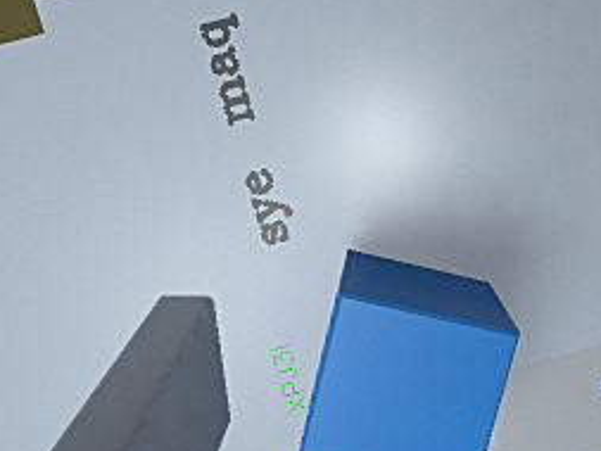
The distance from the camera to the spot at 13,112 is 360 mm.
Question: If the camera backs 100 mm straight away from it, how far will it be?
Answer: 460 mm.

